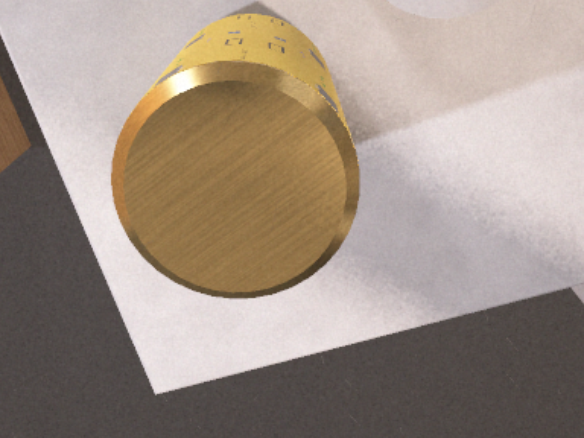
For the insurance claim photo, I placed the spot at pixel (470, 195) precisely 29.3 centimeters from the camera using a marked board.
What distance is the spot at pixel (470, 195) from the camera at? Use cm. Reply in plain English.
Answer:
In camera coordinates, the spot at pixel (470, 195) has a depth of 29.3 centimeters.
